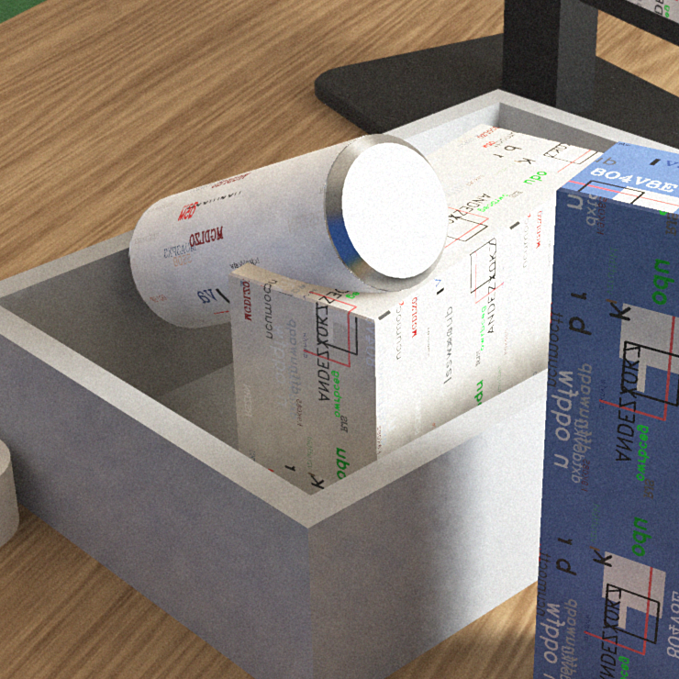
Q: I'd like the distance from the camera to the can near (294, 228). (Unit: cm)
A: 55.6
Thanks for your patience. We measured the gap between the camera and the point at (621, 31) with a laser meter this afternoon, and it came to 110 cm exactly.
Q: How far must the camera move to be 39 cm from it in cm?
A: 71
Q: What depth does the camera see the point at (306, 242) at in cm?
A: 56.2
